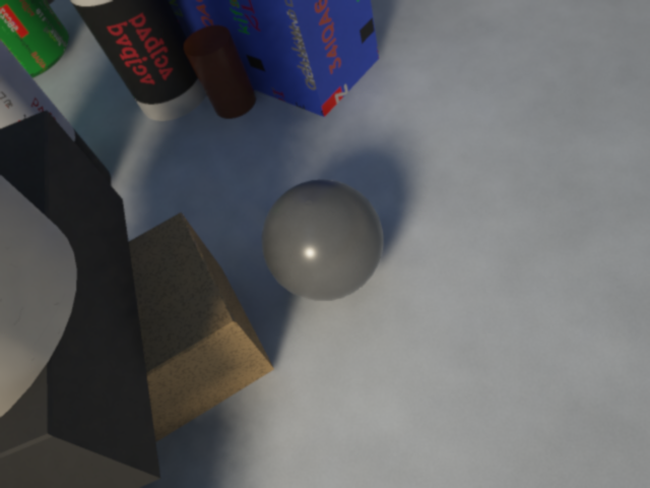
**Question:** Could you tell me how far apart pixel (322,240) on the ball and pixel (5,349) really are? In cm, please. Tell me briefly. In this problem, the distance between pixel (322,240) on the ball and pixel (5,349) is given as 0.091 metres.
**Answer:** Straight line: 9.1 cm.

